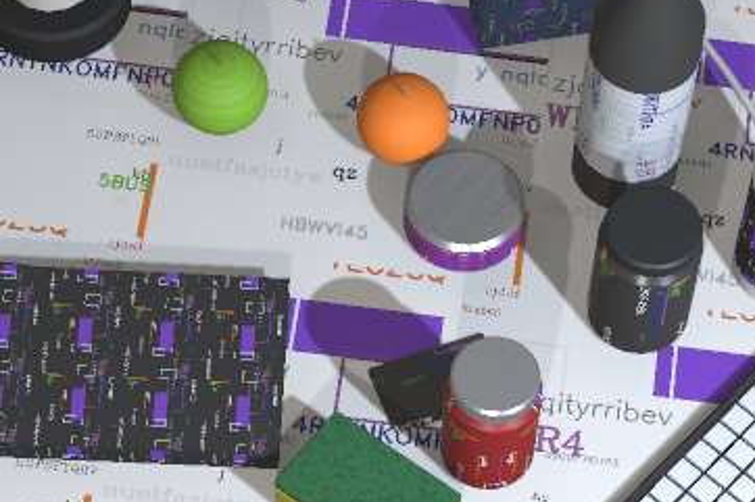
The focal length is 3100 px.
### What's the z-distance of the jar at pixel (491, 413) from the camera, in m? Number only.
2

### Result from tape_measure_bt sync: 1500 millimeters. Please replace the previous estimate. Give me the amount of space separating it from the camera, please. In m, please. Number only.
1.5

